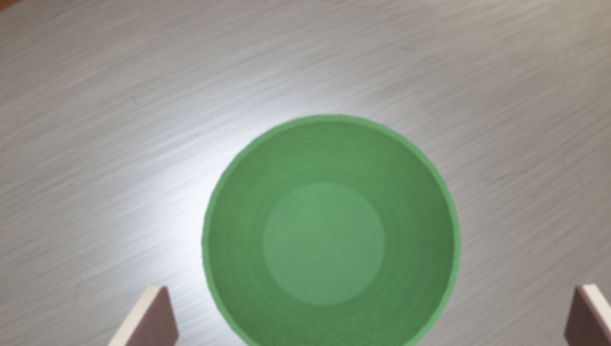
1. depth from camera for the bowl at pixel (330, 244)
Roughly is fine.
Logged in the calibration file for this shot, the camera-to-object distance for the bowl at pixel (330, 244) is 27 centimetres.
Along the camera's viewing axis, the bowl at pixel (330, 244) is 27 centimetres out.
